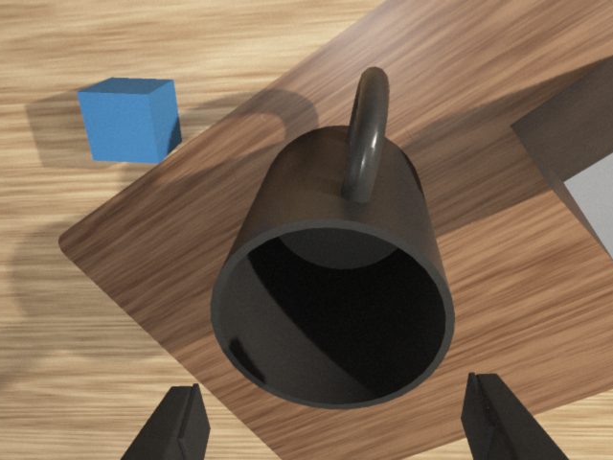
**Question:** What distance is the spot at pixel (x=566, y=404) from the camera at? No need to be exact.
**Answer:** Approx. 30 centimetres

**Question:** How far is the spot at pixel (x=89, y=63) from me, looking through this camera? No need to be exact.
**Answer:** Approx. 22 centimetres

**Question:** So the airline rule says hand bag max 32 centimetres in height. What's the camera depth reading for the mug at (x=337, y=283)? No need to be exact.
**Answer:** Approx. 25 centimetres

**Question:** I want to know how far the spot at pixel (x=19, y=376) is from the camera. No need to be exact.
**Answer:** Approx. 34 centimetres

